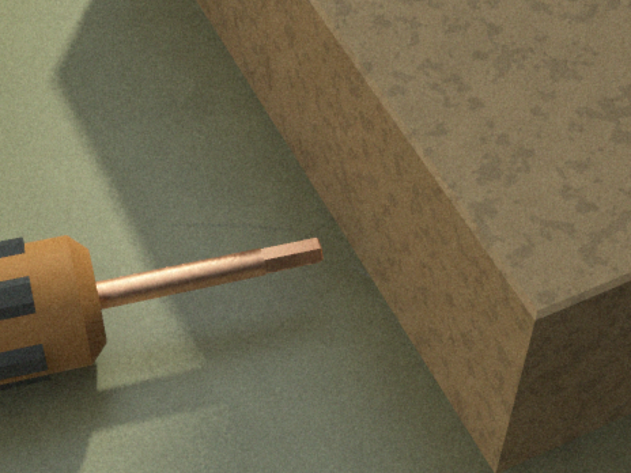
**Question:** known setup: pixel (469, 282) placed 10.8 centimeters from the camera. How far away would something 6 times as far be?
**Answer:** 64.8 centimeters

